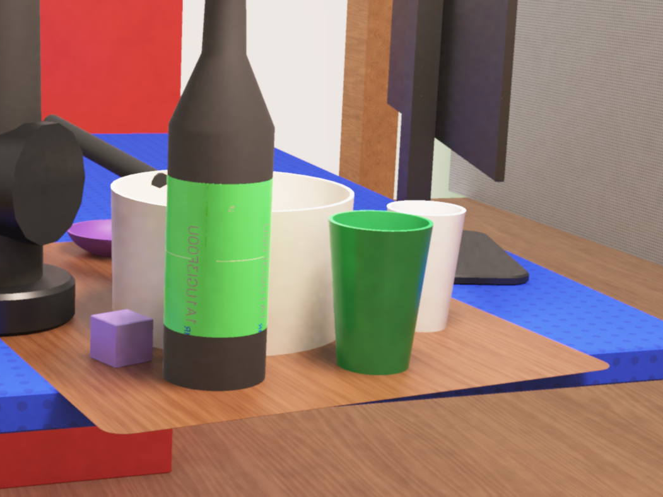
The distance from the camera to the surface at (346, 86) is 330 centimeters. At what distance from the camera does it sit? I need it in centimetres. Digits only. 330
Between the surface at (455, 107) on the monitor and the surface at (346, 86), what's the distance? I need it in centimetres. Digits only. 236
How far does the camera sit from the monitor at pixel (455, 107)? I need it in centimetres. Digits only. 96
